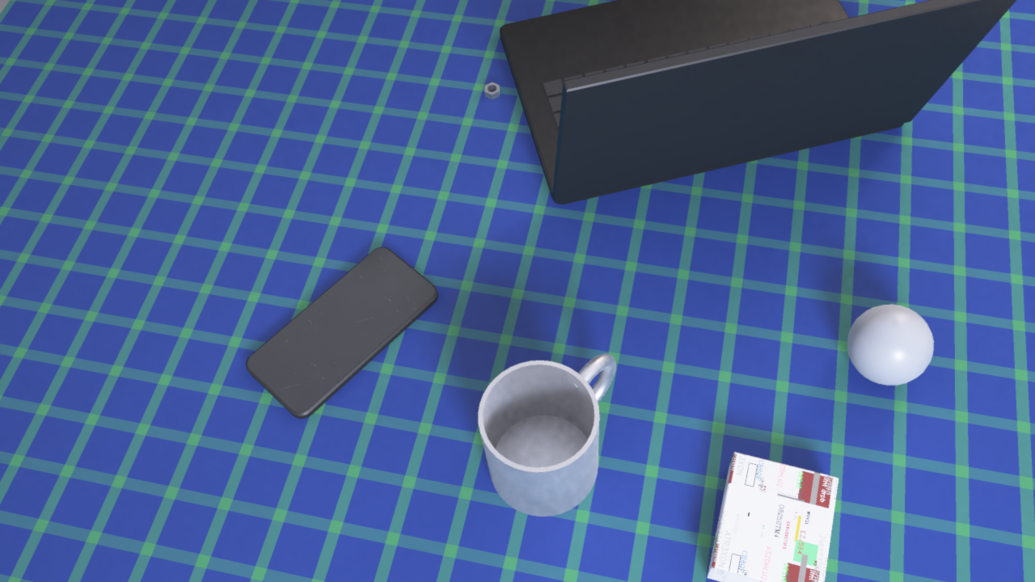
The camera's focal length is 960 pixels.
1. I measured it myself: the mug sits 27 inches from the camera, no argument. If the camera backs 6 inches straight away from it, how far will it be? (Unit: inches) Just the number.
33
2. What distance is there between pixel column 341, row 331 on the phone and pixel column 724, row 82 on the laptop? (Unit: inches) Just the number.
13.2
